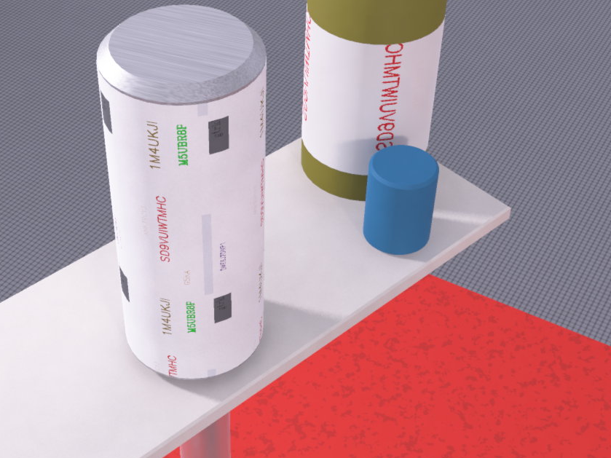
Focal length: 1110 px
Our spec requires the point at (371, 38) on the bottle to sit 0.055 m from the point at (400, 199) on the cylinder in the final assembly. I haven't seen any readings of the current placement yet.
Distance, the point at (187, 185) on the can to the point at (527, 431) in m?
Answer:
around 0.452 m
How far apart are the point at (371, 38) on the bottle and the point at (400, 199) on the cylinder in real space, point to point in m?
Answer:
around 0.065 m
